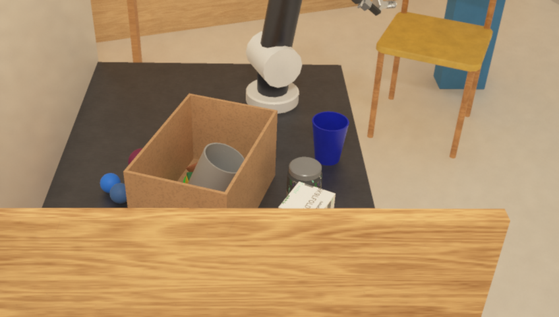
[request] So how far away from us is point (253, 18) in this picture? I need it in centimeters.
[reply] The depth is 412 centimeters.
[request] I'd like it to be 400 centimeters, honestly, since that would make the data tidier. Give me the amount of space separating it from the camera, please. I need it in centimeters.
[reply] 412 centimeters, roughly.
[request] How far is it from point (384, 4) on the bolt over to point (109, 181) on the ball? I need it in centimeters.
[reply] Somewhere around 84 centimeters.
